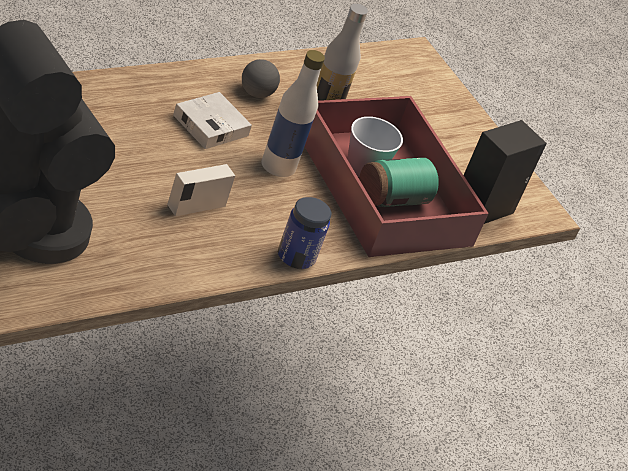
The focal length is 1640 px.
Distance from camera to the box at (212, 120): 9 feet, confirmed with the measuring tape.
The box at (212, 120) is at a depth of 9 feet.
